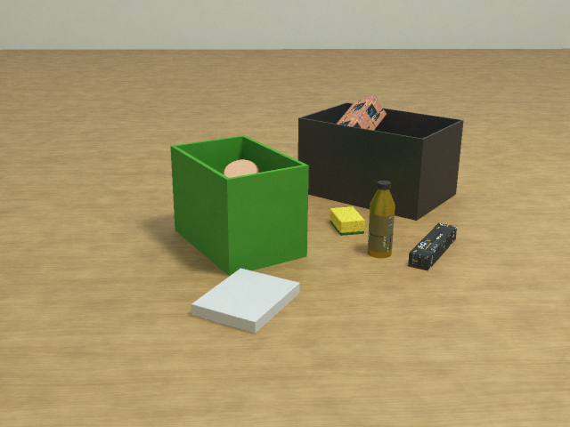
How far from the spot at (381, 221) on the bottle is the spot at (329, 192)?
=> 408 mm
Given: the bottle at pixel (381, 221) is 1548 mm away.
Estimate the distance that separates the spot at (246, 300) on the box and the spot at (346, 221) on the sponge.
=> 450 mm
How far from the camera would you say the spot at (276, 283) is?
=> 1404 mm
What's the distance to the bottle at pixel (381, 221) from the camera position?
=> 1548 mm
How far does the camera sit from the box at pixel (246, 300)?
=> 1335 mm
